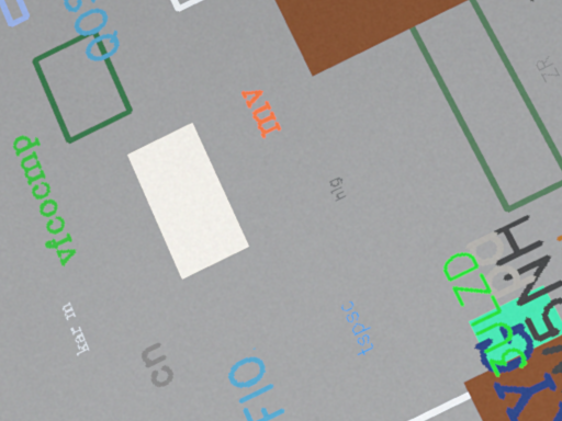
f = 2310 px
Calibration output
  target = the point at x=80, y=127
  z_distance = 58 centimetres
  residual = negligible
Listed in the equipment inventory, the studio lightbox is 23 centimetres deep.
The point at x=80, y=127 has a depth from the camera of 58 centimetres.
